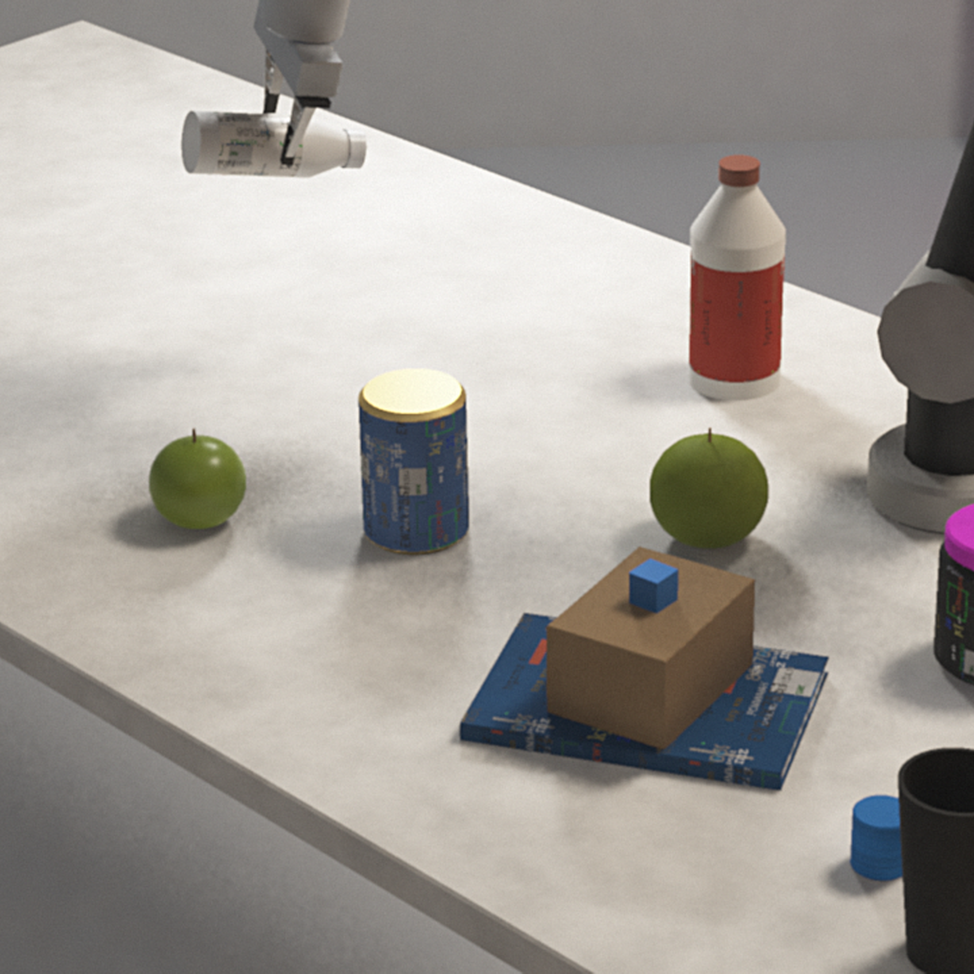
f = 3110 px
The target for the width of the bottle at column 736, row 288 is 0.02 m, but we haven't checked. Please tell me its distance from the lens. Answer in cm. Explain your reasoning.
Physical size ≈ 6.9 cm
Edge pixels: (691, 277), (784, 278)
Apparent size = √((784 − 691)² + (278 − 277)²) = 93 px
Distance from the camera = focal length × physical size / apparent size = 3110 × 6.9 / 93 = 230.7 cm
